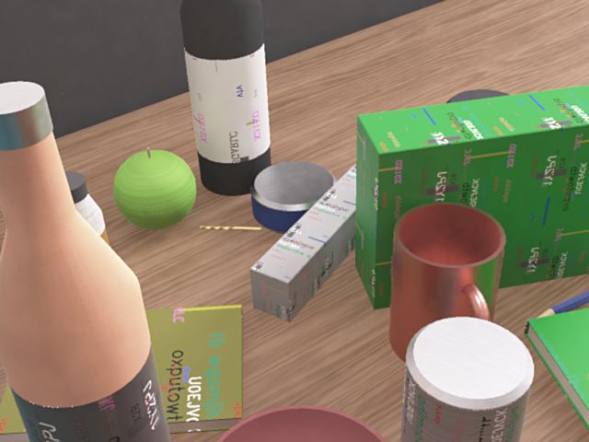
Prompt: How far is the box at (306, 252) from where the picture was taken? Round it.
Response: 65 centimetres

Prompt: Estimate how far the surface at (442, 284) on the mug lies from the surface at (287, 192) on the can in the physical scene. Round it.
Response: 24 centimetres

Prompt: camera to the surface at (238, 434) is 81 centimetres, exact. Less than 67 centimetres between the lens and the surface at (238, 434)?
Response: no

